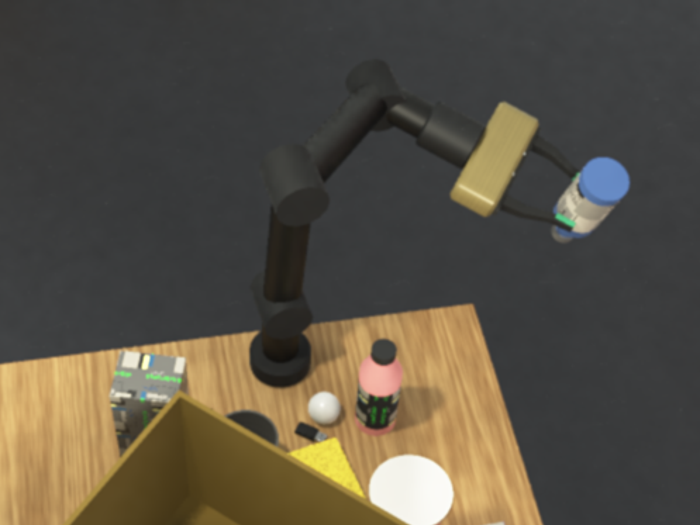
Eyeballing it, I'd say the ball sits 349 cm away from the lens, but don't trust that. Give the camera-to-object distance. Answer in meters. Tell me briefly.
Its depth is about 1.62 m.
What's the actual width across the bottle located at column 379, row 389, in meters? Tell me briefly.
That'd be about 0.05 m.
